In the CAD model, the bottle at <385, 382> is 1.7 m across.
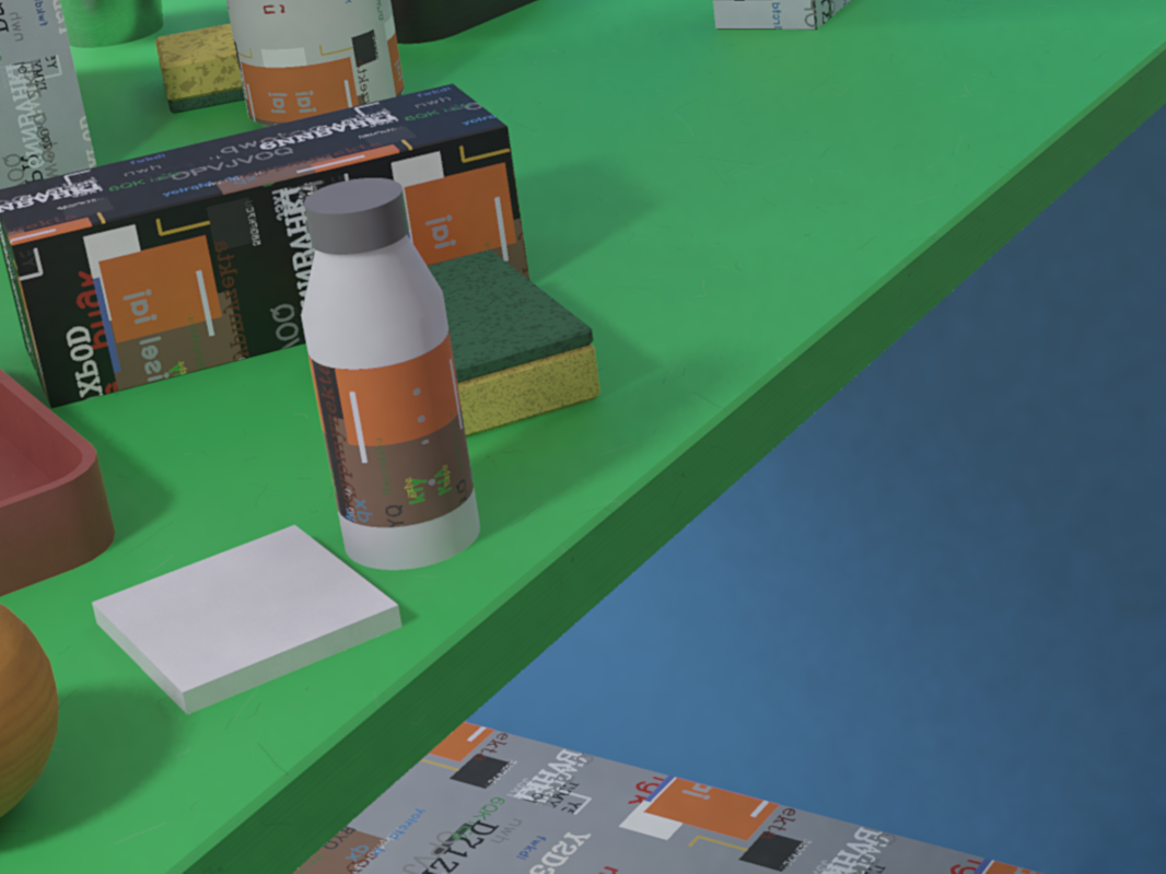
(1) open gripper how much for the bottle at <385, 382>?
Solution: About 1.7 inches, going by the photo. Is 1.7 m a typo?
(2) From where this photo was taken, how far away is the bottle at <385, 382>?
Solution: 28 inches.
